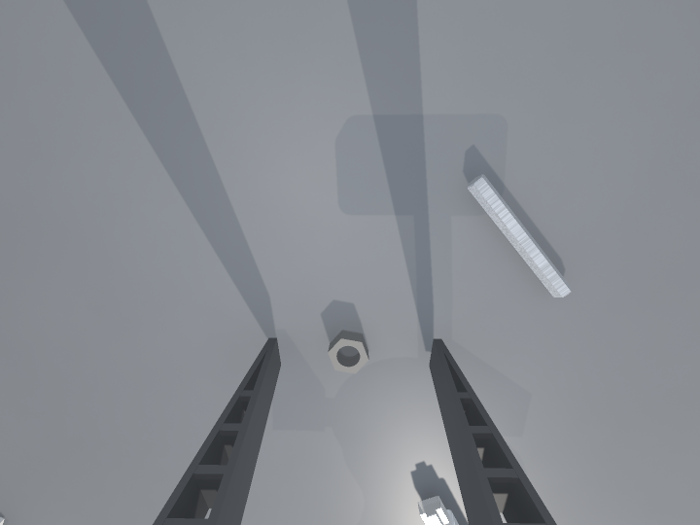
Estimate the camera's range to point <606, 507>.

167 mm.

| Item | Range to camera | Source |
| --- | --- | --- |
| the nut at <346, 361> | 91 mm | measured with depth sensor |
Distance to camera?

91 mm.

